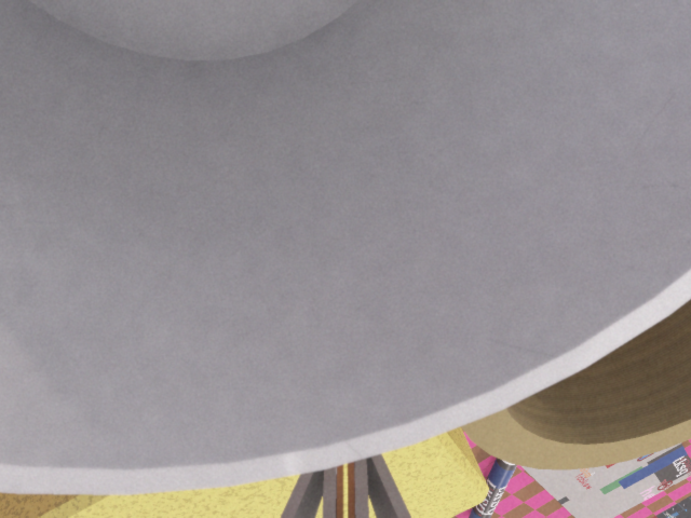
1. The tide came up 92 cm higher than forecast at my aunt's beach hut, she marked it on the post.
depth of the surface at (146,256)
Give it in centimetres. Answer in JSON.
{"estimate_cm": 6.2}
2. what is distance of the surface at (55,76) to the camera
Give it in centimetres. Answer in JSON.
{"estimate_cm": 8.4}
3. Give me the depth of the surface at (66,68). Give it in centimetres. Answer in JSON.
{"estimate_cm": 8.7}
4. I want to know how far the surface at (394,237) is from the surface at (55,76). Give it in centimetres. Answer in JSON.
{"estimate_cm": 5.3}
